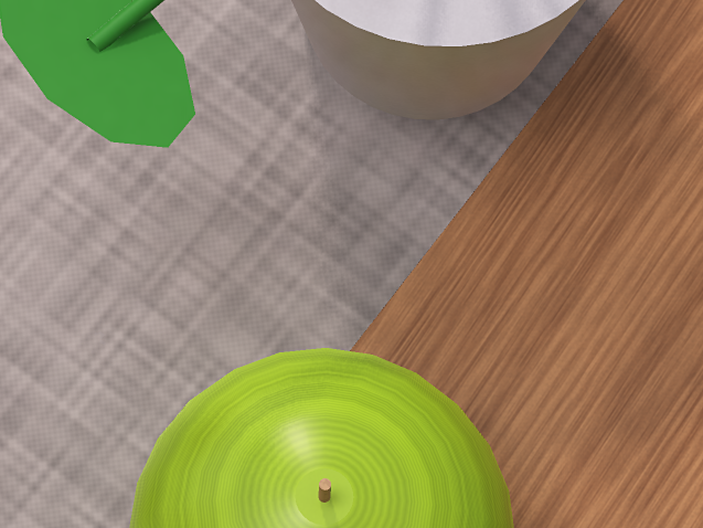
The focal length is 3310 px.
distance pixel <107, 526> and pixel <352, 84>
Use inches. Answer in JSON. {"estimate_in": 4.7}
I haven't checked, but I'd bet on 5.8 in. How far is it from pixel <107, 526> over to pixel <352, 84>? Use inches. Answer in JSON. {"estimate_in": 4.7}
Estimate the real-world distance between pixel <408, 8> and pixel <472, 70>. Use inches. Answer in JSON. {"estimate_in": 1.2}
